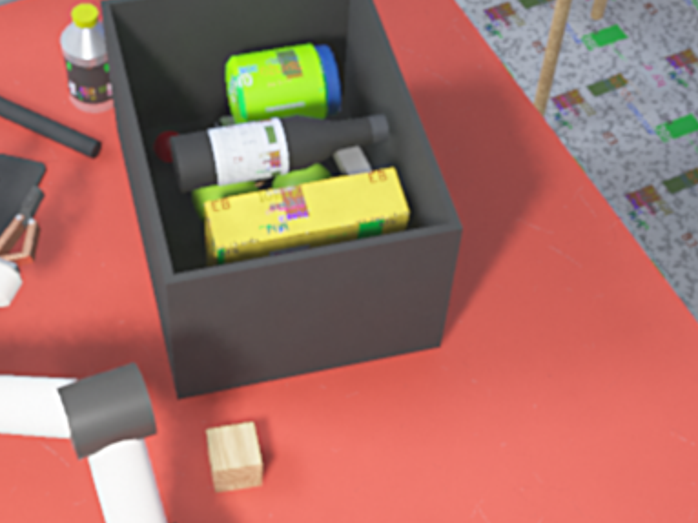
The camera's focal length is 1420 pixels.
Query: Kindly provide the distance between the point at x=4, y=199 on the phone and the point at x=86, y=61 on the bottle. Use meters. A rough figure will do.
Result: approx. 0.2 m
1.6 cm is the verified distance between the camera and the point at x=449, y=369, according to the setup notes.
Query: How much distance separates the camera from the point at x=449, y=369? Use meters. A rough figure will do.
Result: I think there's been a mix-up: it looks like 1.6 m, not 1.6 cm.
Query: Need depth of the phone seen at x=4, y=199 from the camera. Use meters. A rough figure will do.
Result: approx. 1.7 m
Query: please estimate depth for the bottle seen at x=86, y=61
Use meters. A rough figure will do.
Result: approx. 1.7 m
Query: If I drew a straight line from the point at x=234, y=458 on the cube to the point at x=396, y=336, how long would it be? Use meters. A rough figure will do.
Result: approx. 0.2 m
